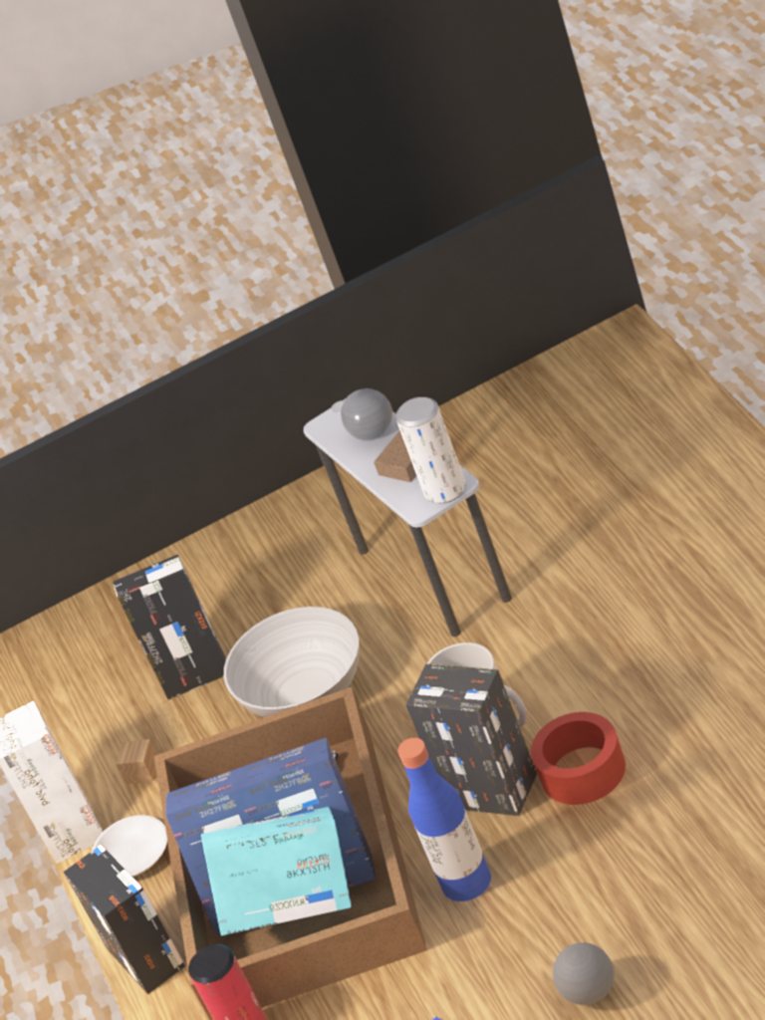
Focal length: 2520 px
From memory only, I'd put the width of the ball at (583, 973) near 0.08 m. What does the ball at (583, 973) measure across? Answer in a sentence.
It's about 0.07 m across.
